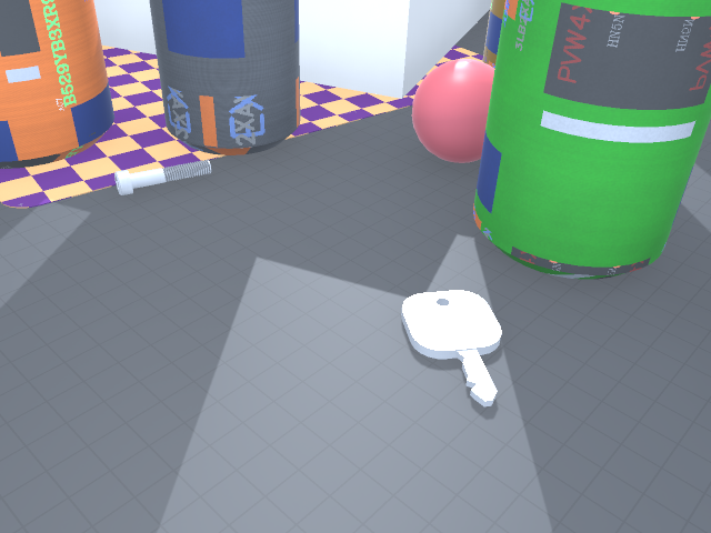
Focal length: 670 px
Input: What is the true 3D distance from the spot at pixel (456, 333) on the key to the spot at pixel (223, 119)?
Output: About 5.5 inches.
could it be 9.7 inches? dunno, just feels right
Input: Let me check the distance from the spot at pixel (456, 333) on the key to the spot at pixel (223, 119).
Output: About 5.5 inches.
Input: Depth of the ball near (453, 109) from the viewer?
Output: About 10.4 inches.
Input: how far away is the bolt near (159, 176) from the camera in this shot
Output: About 10.3 inches.
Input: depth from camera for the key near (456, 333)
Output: About 7.7 inches.
